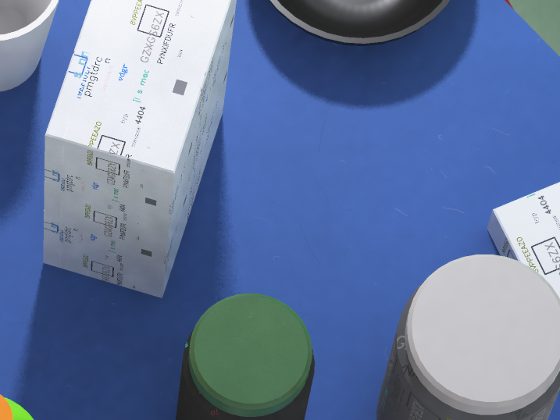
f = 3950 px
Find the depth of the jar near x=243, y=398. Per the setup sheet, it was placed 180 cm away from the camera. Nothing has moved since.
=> 180 cm
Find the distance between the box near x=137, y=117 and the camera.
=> 182 cm
